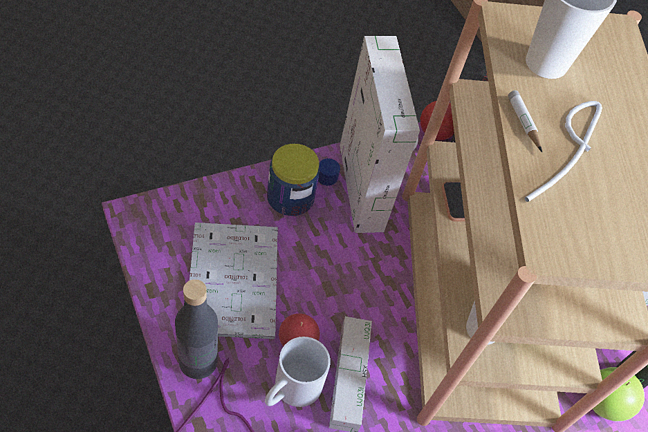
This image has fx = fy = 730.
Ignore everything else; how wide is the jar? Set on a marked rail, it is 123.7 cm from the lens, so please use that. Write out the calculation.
Distance ~ 123.7 cm (from the question)
Edges: (269, 175), (316, 184)
Size in the image = sqrt((316 - 269)**2 + (184 - 175)**2) = 48 px
Actual size = distance * size in the image / focal length = 123.7 * 48 / 730 = 8.1 cm
